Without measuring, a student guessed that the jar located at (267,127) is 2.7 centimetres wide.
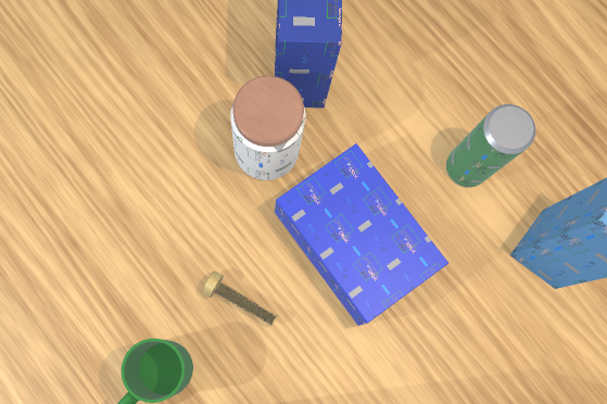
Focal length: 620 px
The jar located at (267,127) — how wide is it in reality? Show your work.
Depth ≈ 63.7 cm
Opposite edges: (231, 128), (303, 128)
Size in pixels = 303 − 231 = 72 px
Physical size = depth × size in pixels / focal length = 63.7 × 72 / 620 = 7.4 cm
